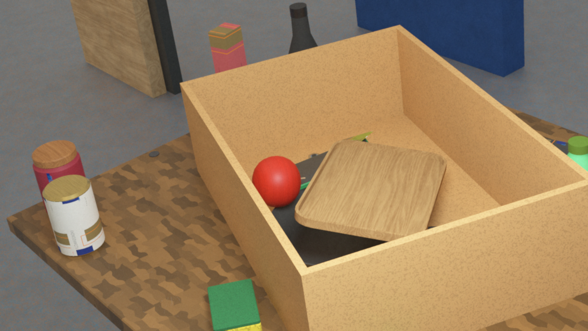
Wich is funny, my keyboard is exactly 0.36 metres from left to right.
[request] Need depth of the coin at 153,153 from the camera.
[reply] Around 1.83 metres
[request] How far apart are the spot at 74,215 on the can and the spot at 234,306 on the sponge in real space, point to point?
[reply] Around 0.32 metres
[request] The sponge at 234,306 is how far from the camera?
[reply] Around 1.38 metres
